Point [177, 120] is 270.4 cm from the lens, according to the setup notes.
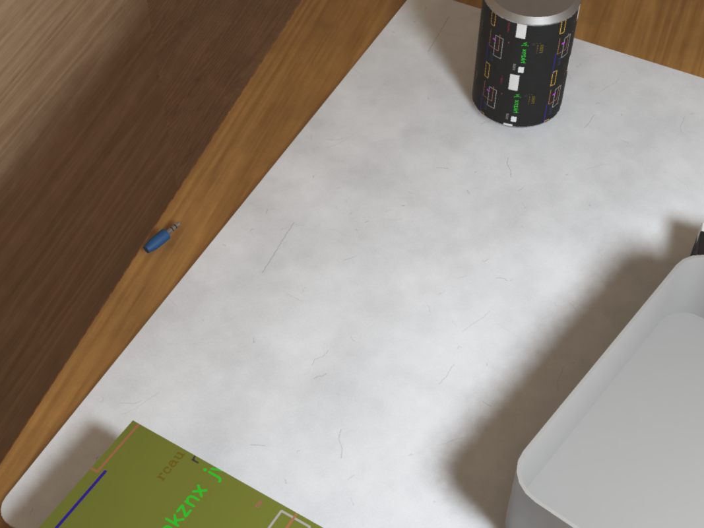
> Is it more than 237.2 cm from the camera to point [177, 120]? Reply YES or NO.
YES
